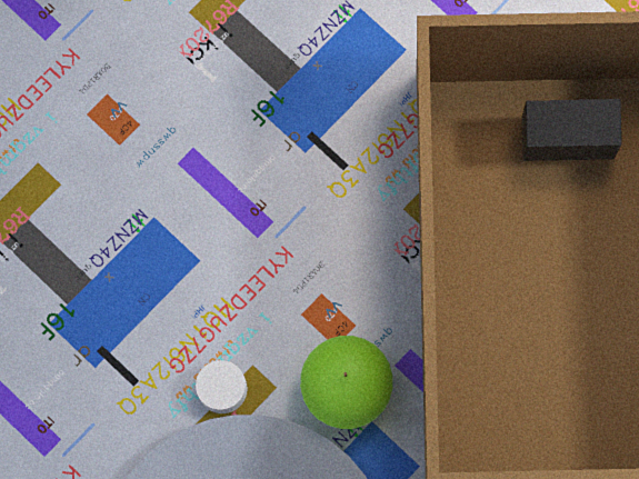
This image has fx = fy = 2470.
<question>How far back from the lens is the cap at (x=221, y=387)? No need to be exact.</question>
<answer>2.1 m.</answer>
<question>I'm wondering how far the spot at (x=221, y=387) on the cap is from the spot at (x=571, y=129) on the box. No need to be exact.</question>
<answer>It's about 0.4 m.</answer>
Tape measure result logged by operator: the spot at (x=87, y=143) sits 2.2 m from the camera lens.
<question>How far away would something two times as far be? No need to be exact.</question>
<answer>That comes to 4.4 m.</answer>
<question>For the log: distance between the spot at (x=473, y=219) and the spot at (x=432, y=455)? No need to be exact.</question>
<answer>0.3 m</answer>
